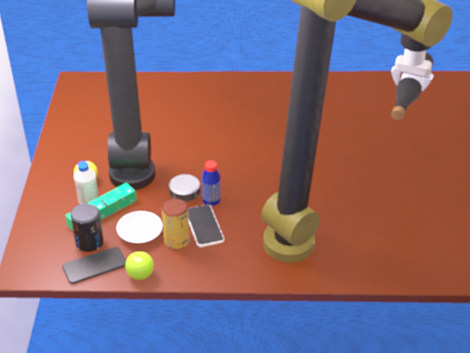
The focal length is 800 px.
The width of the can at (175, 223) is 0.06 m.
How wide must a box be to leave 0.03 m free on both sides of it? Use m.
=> 0.12
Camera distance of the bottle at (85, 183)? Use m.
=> 2.05
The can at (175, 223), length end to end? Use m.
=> 0.12
